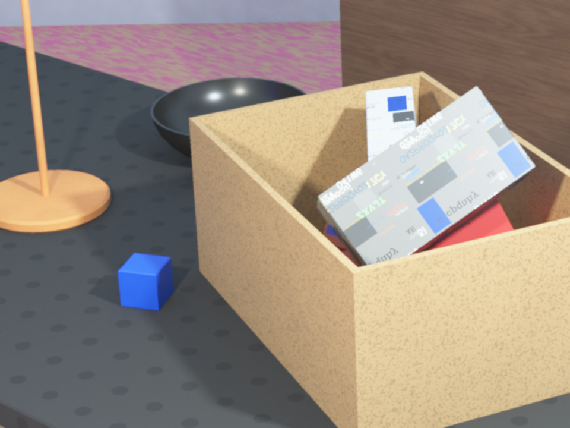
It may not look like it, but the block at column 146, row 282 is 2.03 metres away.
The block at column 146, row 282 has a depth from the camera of 2.03 metres.
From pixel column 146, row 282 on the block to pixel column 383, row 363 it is 0.4 metres.
